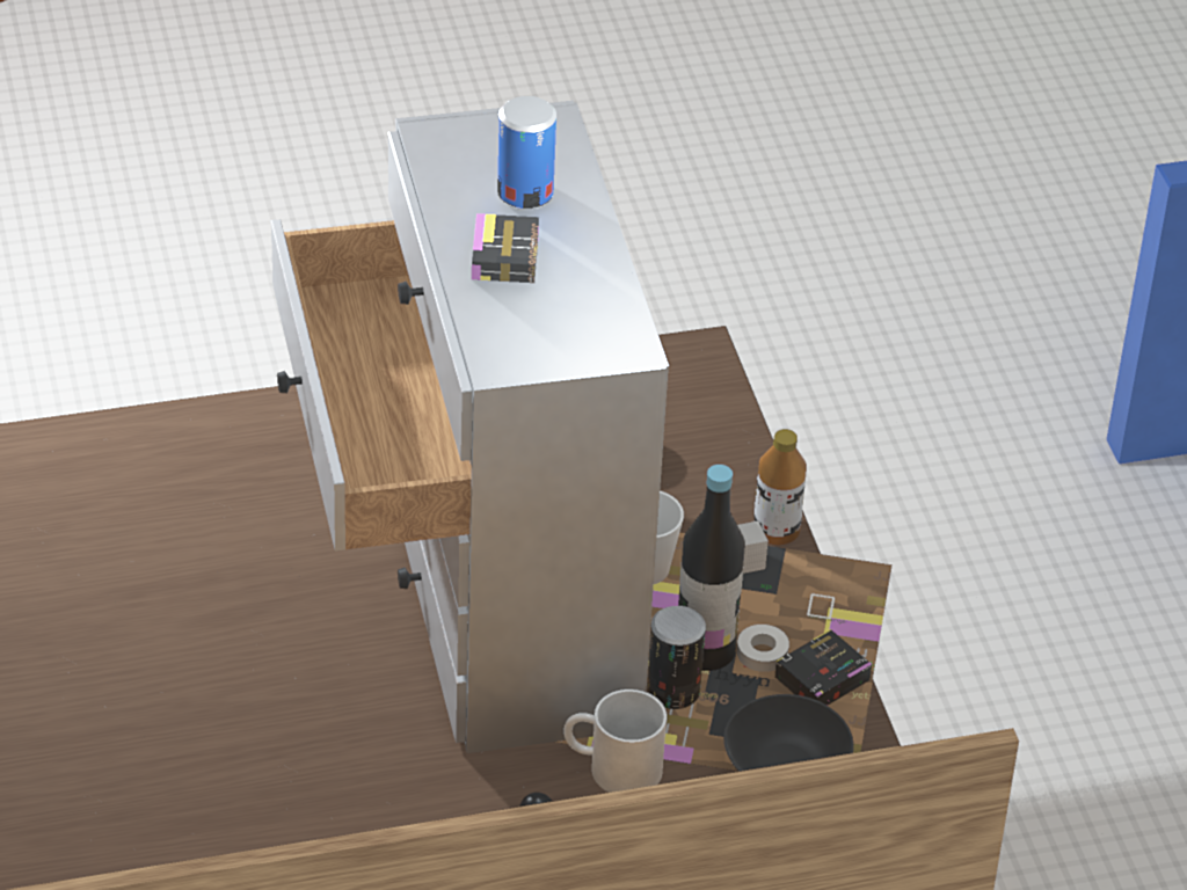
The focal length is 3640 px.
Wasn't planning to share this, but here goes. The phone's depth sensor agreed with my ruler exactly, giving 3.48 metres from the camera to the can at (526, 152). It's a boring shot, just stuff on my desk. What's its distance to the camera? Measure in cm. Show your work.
Distance: about 348.0 cm (from the question)
Answer: 348.0 cm
